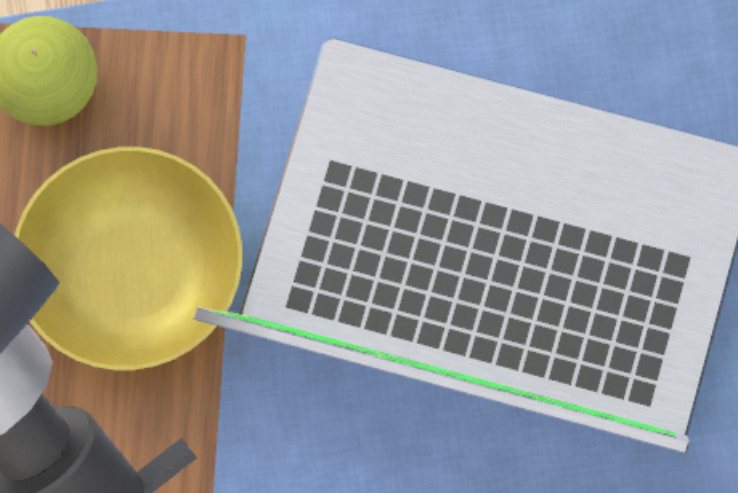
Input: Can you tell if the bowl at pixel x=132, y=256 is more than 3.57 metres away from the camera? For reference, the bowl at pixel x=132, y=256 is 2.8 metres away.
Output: No.
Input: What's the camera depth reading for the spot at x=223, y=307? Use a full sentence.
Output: The camera is separated from the spot at x=223, y=307 by 2.73 metres.
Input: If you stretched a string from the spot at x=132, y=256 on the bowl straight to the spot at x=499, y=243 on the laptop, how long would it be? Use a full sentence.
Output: Going straight from the spot at x=132, y=256 on the bowl to the spot at x=499, y=243 on the laptop covers 0.33 metres.
